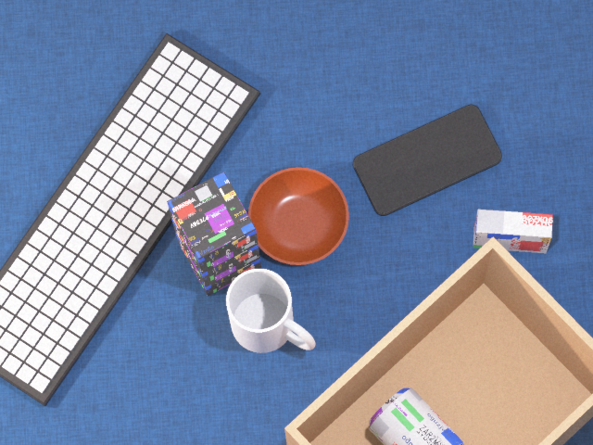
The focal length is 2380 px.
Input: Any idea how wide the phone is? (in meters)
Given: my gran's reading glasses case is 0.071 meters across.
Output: Approximately 0.08 meters
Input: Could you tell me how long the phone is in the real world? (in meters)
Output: Approximately 0.16 meters
